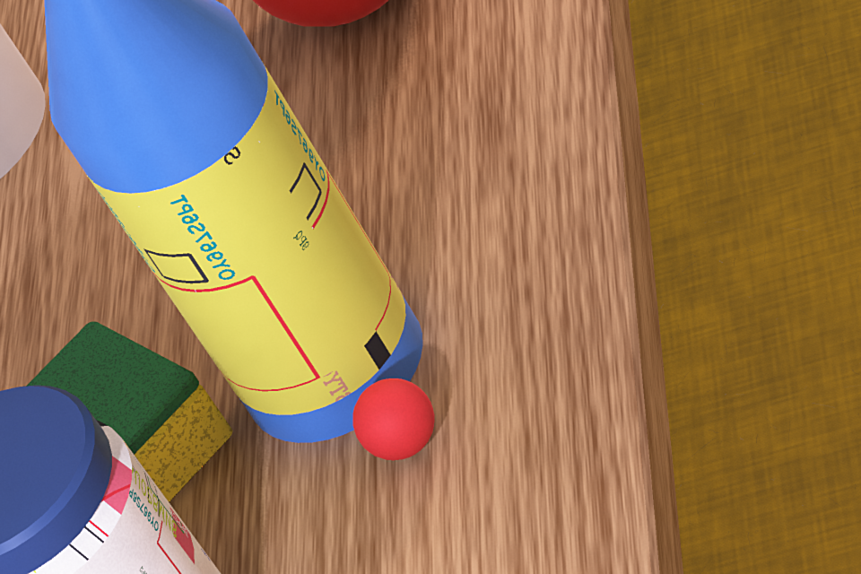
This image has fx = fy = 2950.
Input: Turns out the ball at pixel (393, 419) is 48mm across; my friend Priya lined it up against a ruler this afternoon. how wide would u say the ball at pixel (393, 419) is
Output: 48mm
